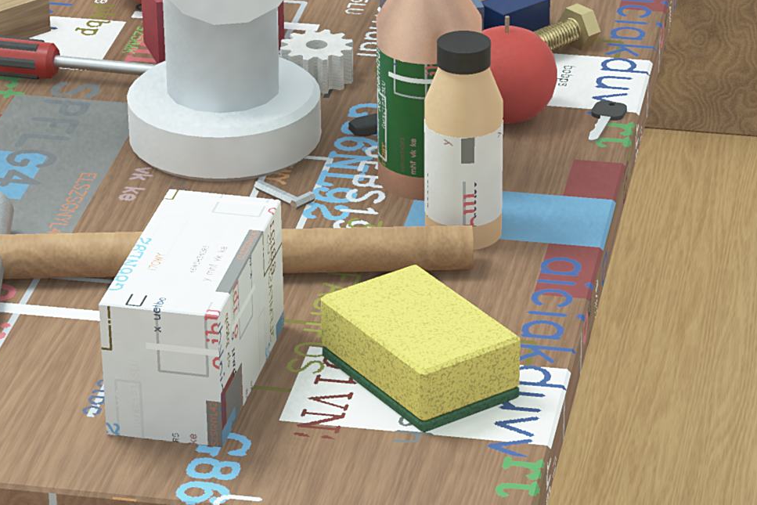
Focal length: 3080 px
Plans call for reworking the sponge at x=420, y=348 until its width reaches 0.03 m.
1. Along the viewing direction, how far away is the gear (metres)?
1.91
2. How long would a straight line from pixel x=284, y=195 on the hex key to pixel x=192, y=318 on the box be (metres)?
0.27
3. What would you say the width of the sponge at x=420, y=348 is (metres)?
0.07
